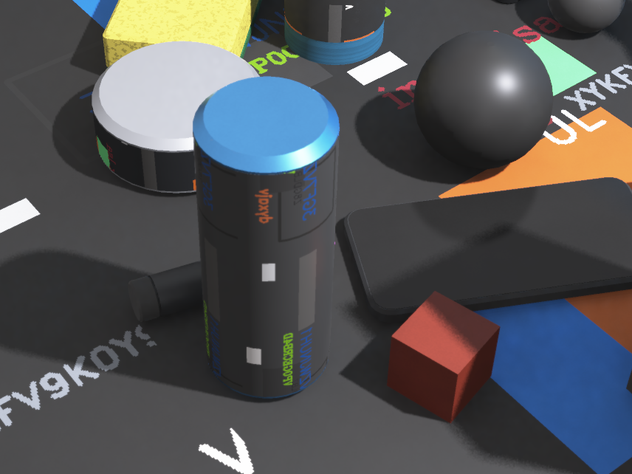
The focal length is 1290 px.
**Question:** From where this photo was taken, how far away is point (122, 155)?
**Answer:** 615 mm

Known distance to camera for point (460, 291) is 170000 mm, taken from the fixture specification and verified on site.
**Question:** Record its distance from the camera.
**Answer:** It looks closer to 574 mm, so I'd double-check that 170000 mm.

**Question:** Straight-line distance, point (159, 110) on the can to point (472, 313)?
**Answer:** 188 mm

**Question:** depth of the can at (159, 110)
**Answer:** 617 mm

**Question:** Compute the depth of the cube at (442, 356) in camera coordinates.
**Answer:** 516 mm

